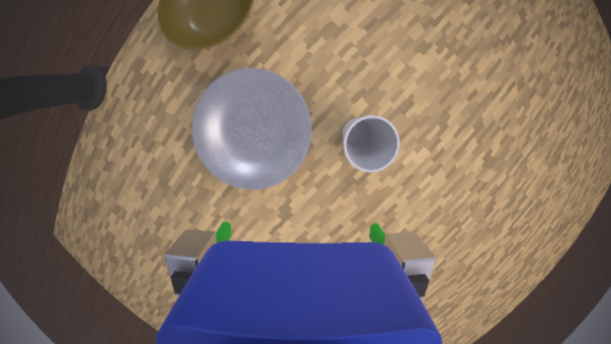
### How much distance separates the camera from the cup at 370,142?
About 39.1 cm

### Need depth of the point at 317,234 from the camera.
About 44.9 cm

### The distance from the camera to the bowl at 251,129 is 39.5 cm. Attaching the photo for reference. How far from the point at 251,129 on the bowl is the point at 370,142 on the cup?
About 18.6 cm

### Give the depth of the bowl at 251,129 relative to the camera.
39.5 cm

